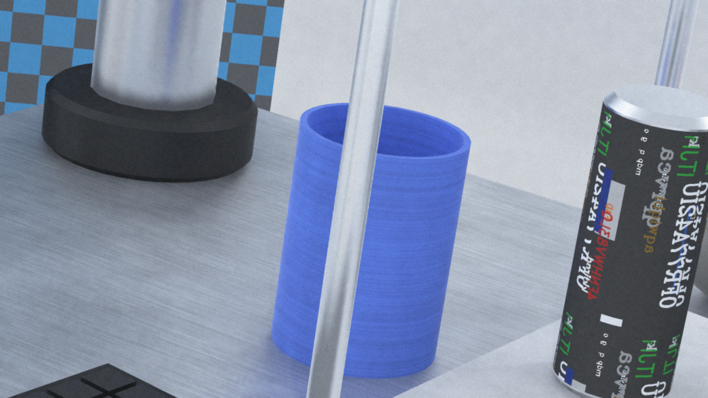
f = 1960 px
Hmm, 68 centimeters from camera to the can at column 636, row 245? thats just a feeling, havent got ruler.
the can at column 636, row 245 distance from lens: 82.3 centimeters
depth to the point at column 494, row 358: 88.3 centimeters
